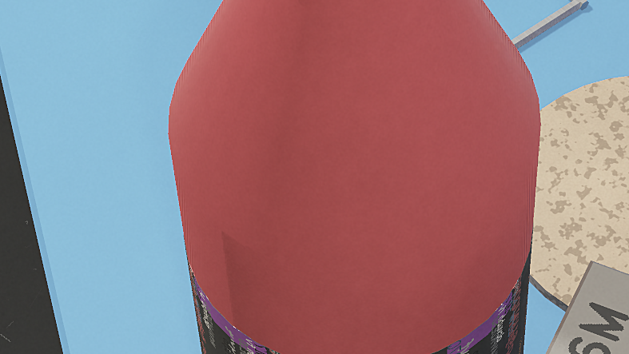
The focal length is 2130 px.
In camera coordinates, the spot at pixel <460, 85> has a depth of 40.3 centimeters.
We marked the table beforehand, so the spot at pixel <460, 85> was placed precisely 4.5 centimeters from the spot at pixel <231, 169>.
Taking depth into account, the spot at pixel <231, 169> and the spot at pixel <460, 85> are 4.5 centimeters apart.
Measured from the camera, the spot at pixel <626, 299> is 38.7 centimeters away.
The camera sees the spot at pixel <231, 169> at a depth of 39.1 centimeters.
